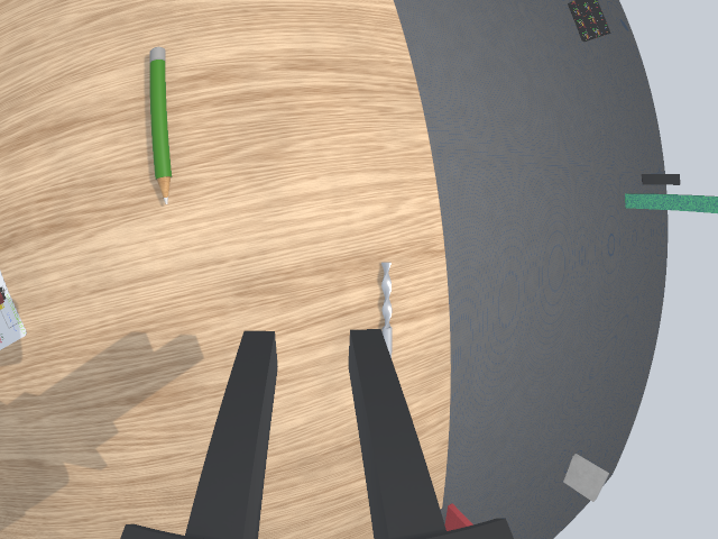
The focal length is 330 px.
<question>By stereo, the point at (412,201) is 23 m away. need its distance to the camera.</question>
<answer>That 23 m doesn't fit this picture. I'd estimate 23 cm.</answer>
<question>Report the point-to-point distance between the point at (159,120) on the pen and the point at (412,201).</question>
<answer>Roughly 17 cm</answer>
